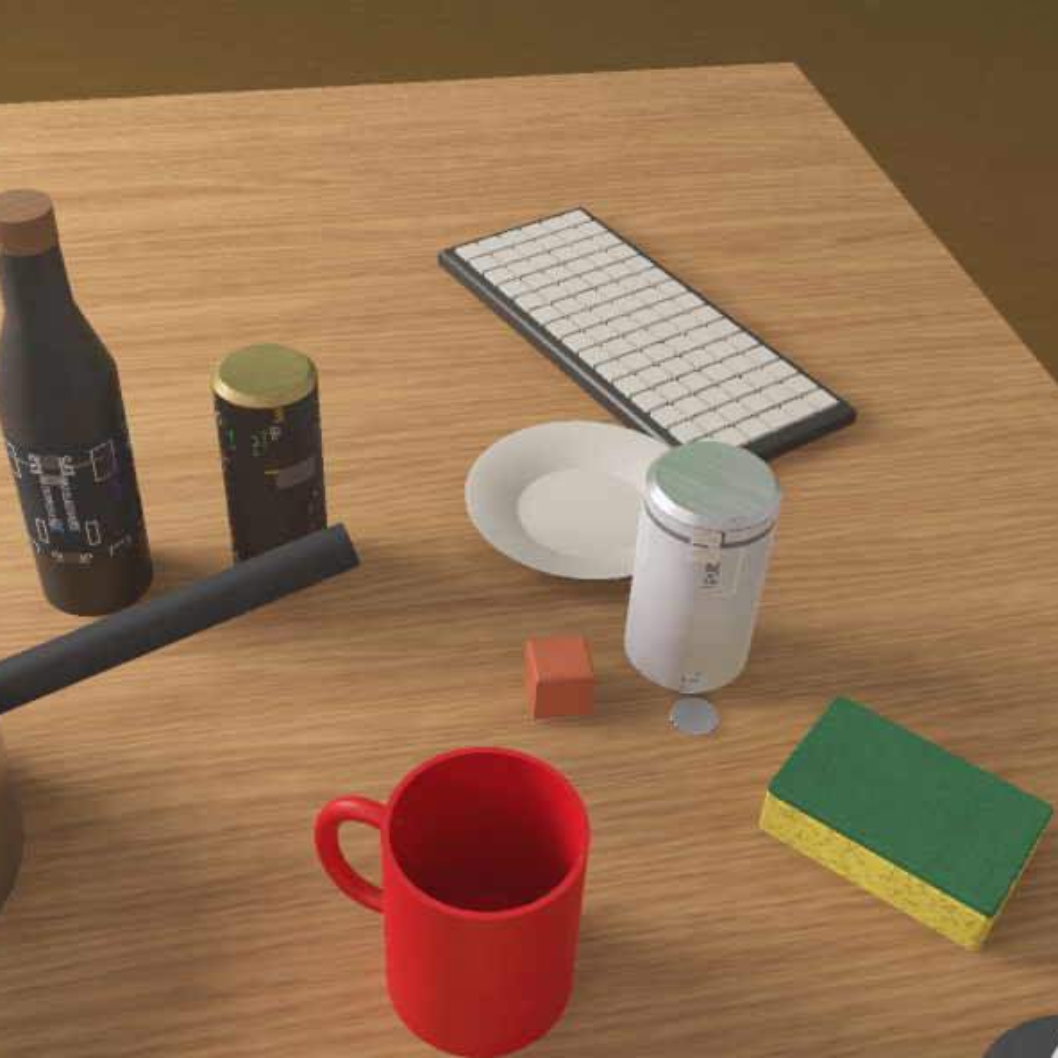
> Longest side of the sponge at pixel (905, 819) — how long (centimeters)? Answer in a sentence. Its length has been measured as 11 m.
11 m can't be right. It looks like about 11.2cm.
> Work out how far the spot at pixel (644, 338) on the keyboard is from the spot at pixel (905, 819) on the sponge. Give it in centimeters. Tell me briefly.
roughly 41.5cm
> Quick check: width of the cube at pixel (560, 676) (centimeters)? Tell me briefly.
3.4cm or so.
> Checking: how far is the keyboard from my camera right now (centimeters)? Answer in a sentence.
I'd say 96cm.
